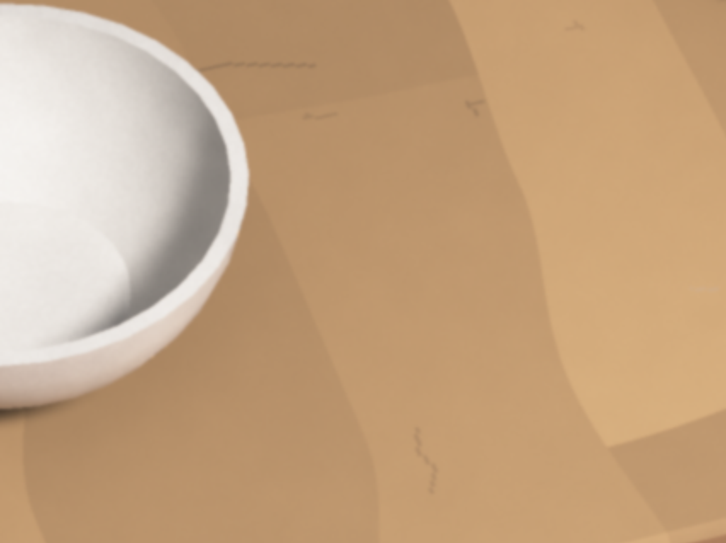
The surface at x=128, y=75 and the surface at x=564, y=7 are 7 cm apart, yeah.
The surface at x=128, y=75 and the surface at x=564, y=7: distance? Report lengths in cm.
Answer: 7 cm
